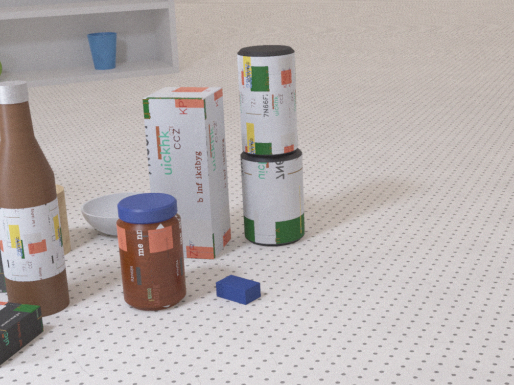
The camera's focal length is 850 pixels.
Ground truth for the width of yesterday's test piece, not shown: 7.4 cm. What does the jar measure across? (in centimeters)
My estimate is 6.2 cm.
